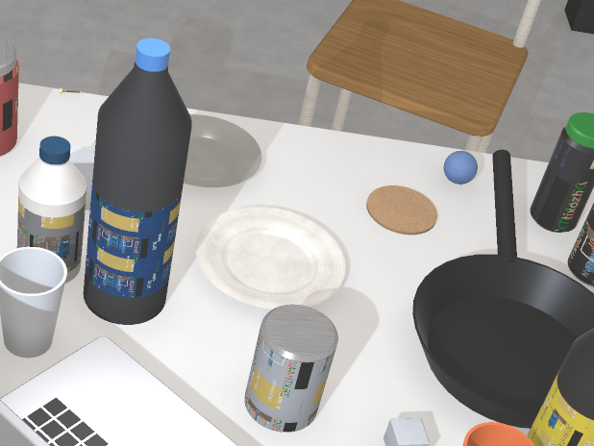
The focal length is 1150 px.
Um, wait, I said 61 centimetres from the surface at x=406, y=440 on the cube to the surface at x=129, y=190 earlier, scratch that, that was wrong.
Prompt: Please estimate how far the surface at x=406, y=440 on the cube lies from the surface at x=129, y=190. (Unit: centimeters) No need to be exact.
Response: Approximately 35 centimetres.

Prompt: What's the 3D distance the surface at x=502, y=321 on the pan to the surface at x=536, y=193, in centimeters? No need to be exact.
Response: approx 22 centimetres

